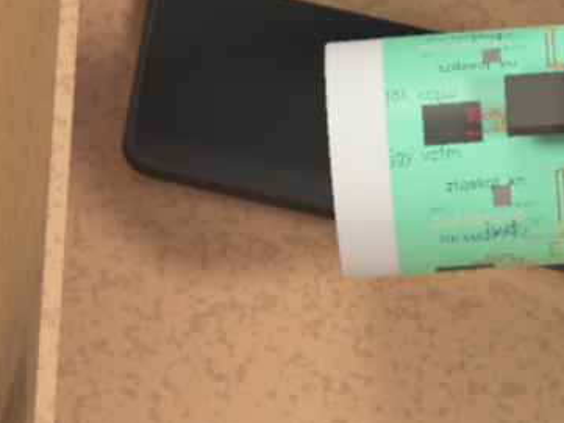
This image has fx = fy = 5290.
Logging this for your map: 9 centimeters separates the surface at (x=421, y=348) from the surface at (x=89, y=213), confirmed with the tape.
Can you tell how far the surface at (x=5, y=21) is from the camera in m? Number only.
1.29

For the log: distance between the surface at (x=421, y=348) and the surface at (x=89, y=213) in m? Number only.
0.09

